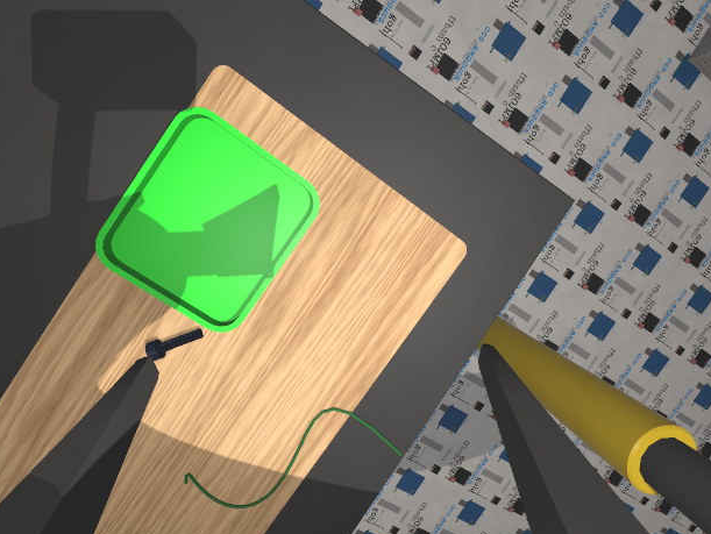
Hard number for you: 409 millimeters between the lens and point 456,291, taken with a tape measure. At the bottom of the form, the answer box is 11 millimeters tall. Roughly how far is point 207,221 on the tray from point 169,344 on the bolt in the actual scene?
123 millimeters

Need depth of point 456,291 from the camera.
409 millimeters

